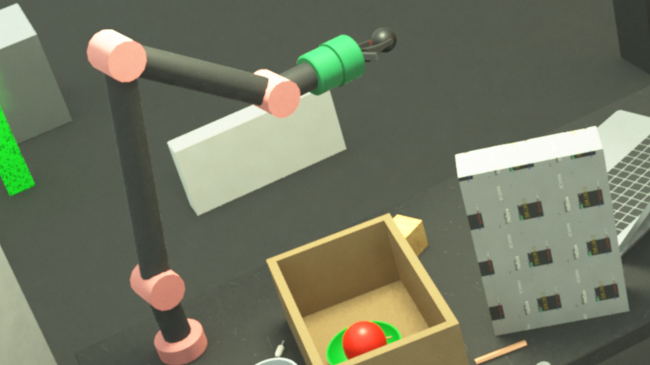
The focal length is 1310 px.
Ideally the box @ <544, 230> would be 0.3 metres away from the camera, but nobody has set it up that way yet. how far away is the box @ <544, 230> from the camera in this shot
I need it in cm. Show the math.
Actual size ≈ 19.1 cm
Opposite edges: (475, 246), (614, 218)
Apparent size = sqrt((614 - 475)^2 + (246 - 218)^2) = 142 px
Depth = focal length * actual size / apparent size = 1310 * 19.1 / 142 = 176.2 cm
